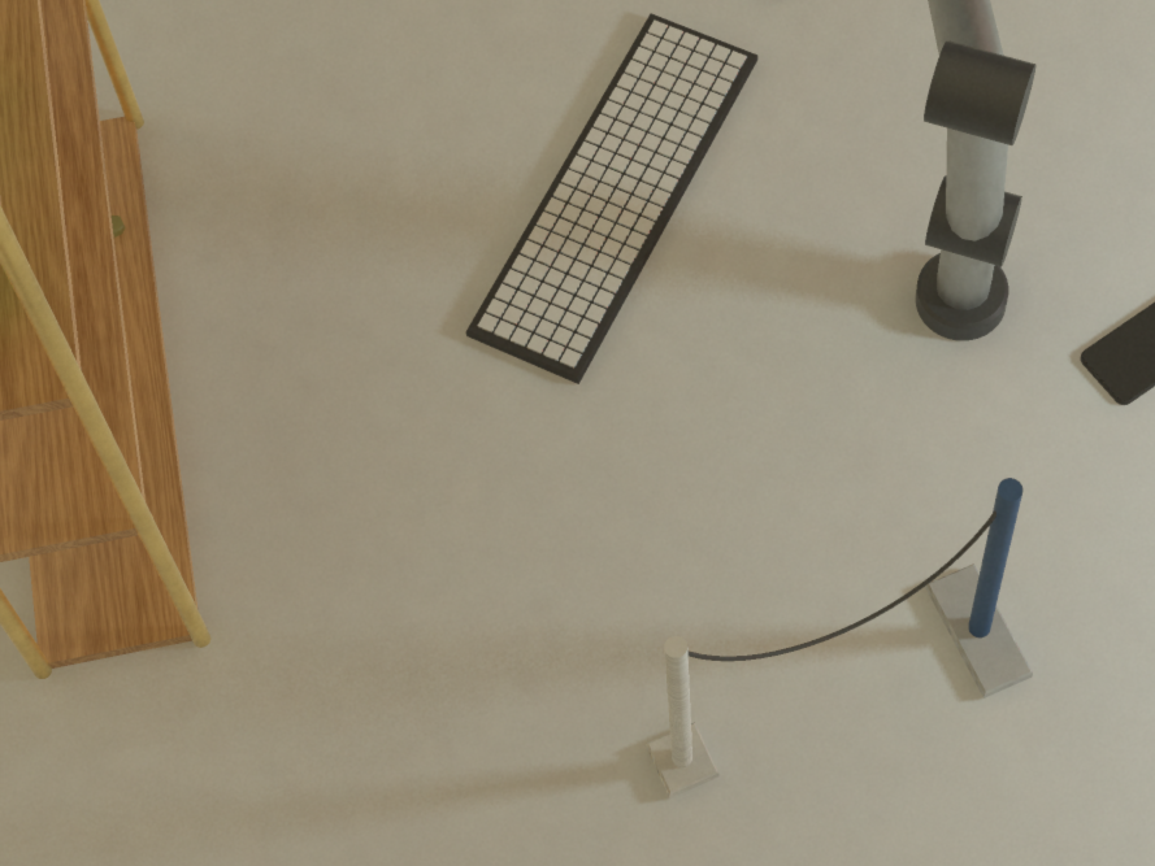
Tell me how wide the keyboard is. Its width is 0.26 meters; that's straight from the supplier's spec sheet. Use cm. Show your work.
Actual size = 26.0 cm (as stated)
So the width is 26.0 cm.
